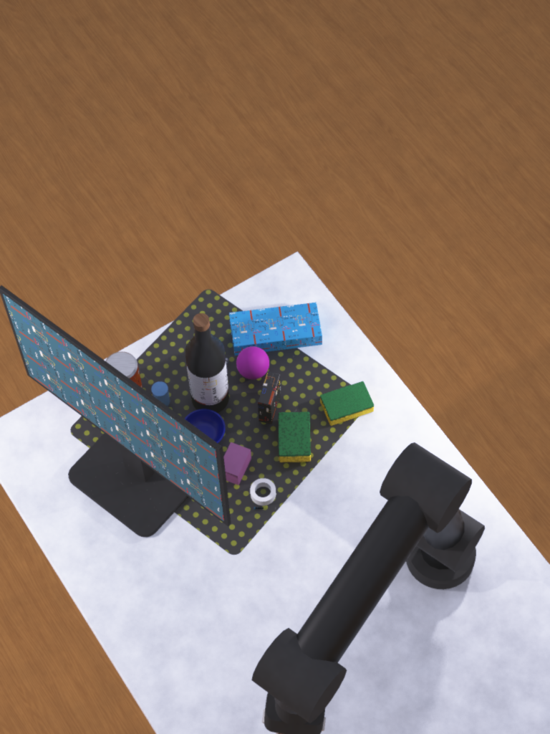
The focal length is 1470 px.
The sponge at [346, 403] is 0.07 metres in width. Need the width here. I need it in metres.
0.07 metres.

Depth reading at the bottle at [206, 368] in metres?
2.96 metres.

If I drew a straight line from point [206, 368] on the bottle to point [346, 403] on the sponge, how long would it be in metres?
0.33 metres.

